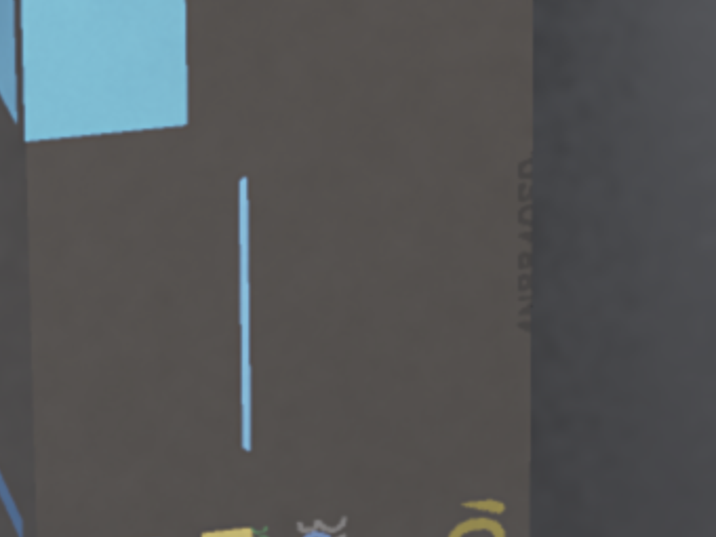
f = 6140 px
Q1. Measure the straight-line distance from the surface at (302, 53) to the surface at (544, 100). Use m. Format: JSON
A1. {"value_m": 0.488}

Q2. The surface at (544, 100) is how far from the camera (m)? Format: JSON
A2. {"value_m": 1.157}

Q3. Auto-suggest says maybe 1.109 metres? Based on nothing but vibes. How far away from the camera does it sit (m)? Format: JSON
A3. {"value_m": 1.157}

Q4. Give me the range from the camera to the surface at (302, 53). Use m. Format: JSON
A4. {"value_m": 0.671}

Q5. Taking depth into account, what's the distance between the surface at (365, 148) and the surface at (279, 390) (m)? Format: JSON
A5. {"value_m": 0.03}

